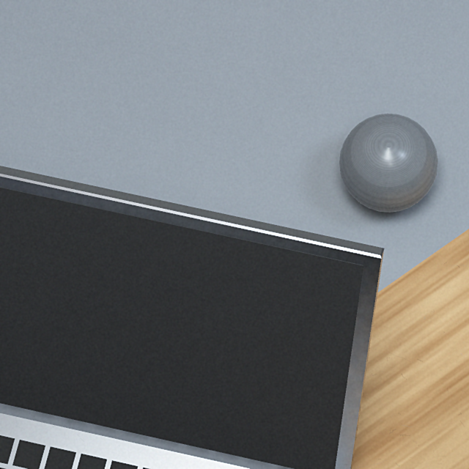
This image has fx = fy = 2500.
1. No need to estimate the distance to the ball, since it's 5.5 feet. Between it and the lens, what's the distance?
The answer is 5.5 feet.
